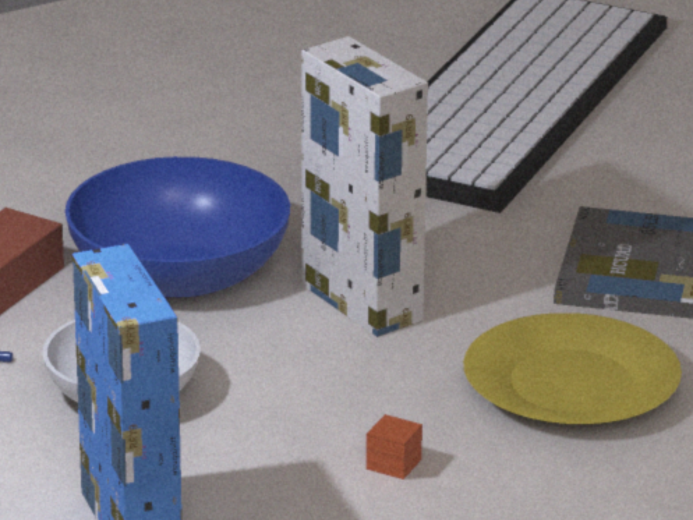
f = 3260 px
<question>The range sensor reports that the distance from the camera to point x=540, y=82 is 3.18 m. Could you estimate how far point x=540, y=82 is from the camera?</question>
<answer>The camera is 3.18 m from point x=540, y=82.</answer>
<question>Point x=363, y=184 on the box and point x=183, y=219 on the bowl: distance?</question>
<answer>It comes to 0.26 m.</answer>
